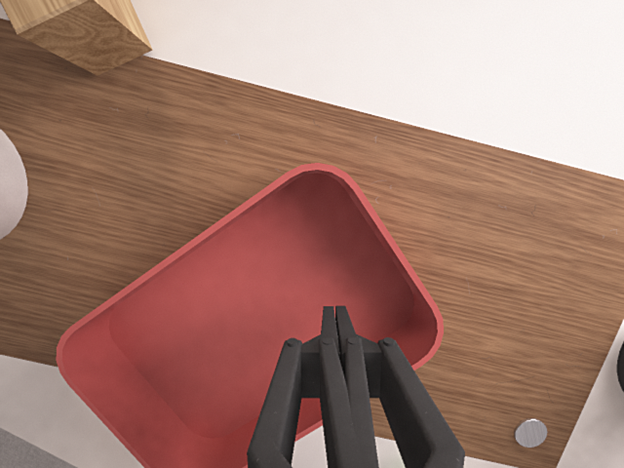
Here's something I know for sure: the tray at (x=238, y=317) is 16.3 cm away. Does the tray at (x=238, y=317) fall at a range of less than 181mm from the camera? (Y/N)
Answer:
Y.
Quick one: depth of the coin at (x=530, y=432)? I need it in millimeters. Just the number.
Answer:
175
